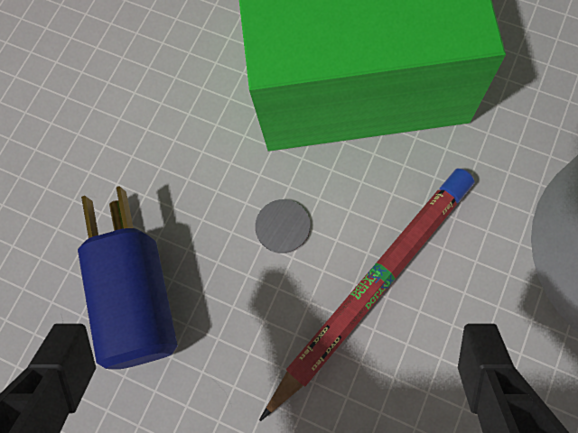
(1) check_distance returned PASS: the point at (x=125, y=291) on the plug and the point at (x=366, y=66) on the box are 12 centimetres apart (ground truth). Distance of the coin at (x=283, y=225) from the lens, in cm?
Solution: 24.1 centimetres
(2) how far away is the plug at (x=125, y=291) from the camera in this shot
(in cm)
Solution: 21.1 centimetres
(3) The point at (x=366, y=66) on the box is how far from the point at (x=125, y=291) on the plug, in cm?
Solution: 12 centimetres
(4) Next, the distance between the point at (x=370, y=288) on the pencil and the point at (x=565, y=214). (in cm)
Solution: 7.7 centimetres
